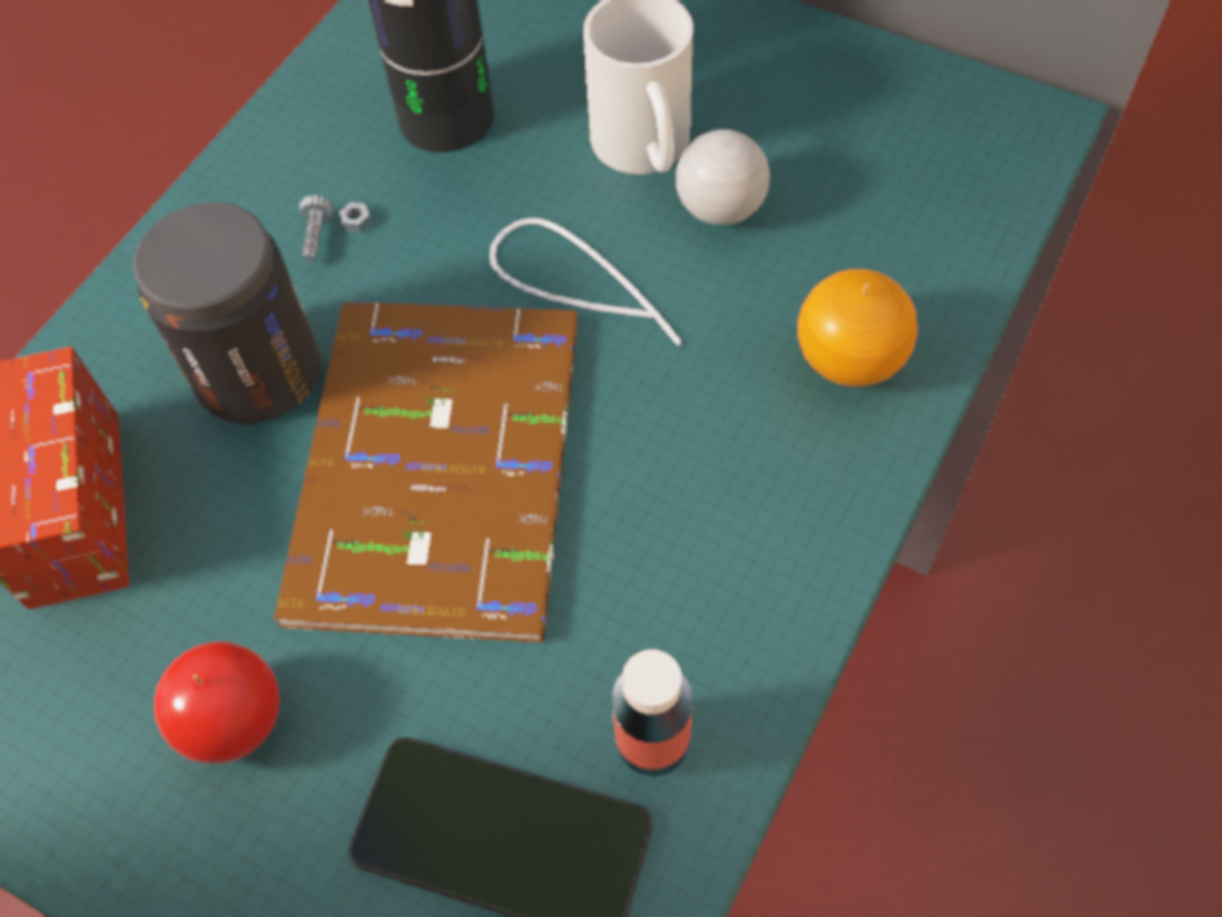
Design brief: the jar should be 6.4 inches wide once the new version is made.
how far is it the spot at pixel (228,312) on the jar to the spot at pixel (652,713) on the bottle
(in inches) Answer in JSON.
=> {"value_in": 13.8}
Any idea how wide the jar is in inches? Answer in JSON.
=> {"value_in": 3.3}
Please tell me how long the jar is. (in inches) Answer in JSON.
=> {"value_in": 5.9}
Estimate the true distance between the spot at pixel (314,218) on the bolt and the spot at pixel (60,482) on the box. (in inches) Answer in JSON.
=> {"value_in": 11.2}
